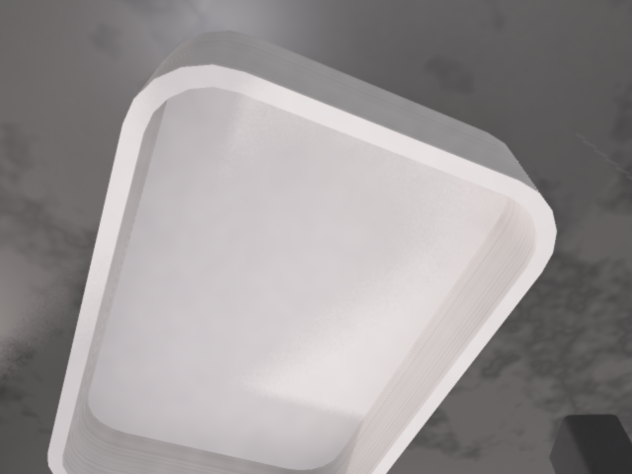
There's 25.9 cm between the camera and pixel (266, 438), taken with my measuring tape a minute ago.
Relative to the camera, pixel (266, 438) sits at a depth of 25.9 cm.
